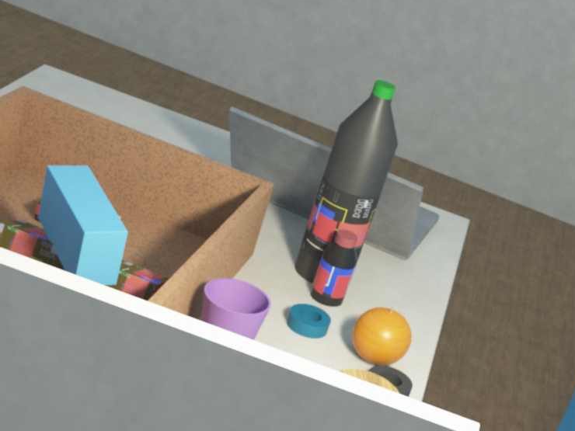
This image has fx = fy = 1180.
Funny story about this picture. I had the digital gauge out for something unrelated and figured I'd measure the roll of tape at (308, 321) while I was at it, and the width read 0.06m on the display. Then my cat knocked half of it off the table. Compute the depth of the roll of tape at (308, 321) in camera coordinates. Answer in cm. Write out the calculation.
Physical size ~ 6.0 cm (your figure)
Edges: (288, 314), (328, 327)
Size in pixels = sqrt((328 - 288)**2 + (327 - 314)**2) = 42 px
Depth = focal length * physical size / size in pixels = 1180 * 6.0 / 42 = 168.6 cm
